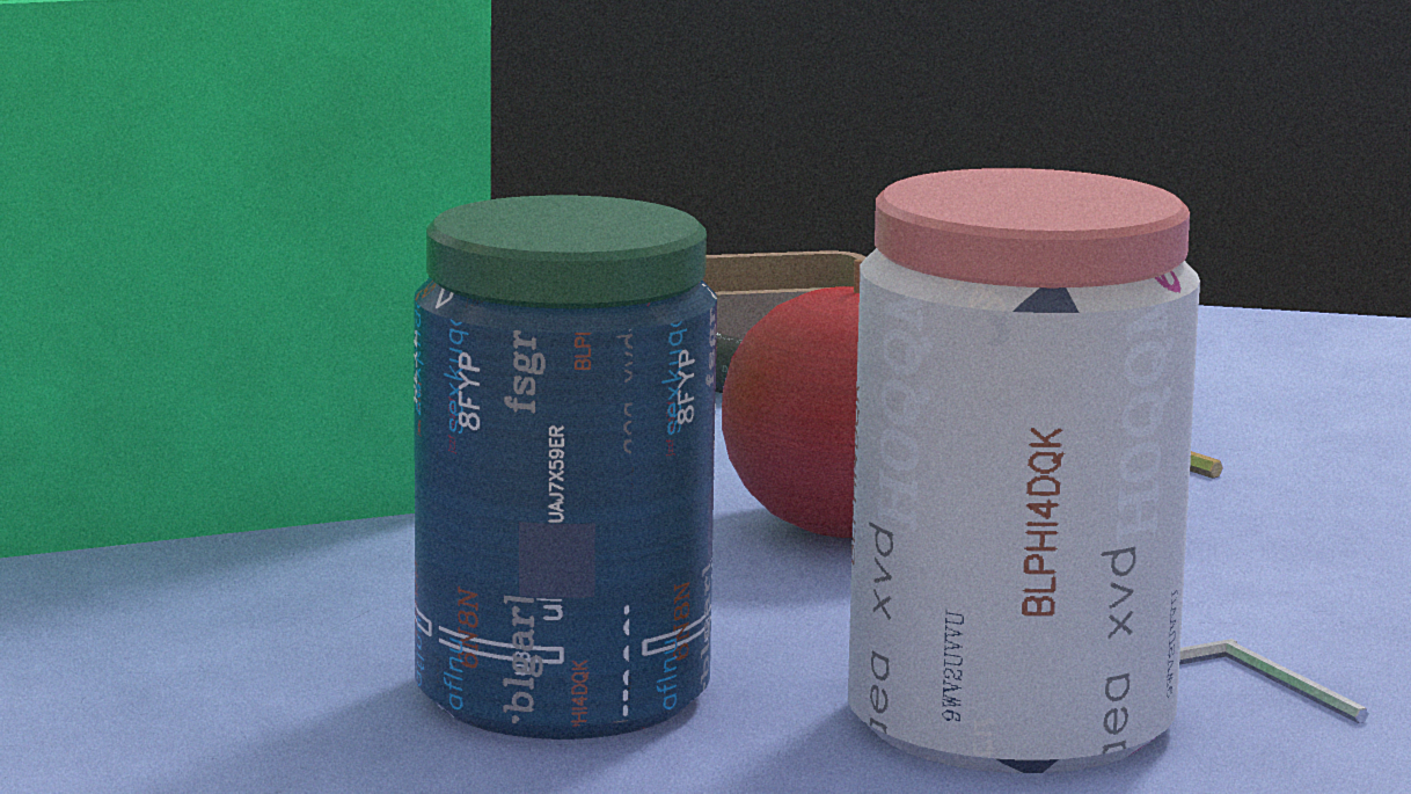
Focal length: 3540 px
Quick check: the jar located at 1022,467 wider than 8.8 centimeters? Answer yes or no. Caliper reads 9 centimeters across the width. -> Yes.
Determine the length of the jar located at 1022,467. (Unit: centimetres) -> 16.7
